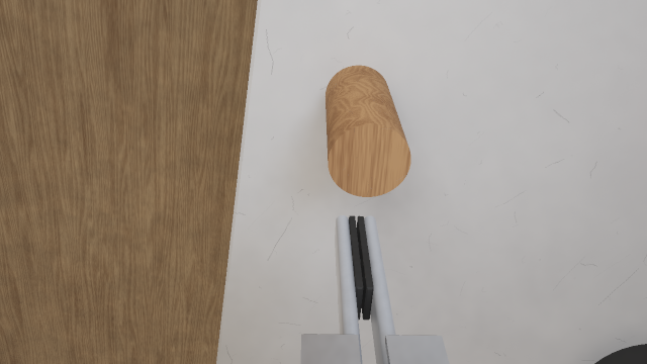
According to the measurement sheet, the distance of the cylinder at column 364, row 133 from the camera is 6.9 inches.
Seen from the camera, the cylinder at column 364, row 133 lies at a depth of 6.9 inches.
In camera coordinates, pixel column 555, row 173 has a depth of 10.3 inches.
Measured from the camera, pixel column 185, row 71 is 41.6 inches away.
